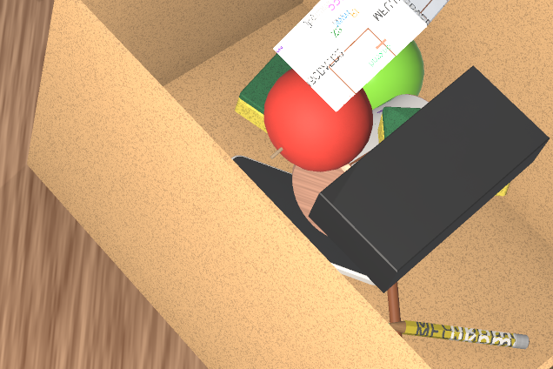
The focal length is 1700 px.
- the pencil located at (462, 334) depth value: 127.1 cm
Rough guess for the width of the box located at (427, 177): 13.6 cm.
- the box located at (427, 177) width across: 7.5 cm
